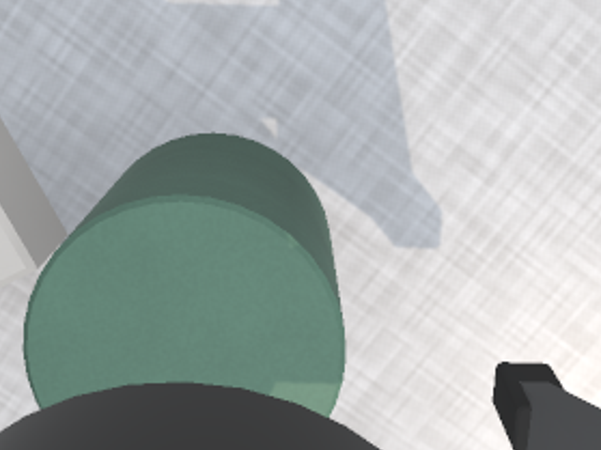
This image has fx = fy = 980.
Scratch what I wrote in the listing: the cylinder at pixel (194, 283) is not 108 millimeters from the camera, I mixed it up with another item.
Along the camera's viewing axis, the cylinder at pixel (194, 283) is 151 millimeters out.
